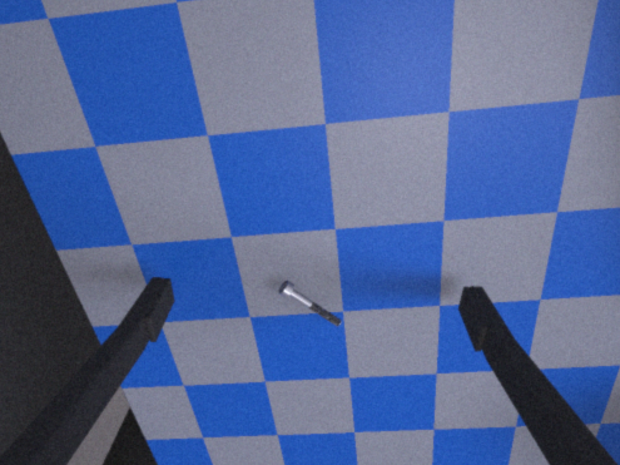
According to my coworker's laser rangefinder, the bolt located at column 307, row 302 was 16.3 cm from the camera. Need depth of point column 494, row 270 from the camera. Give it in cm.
15.7
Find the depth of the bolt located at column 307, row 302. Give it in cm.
16.3
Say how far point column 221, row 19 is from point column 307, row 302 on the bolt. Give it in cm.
9.9
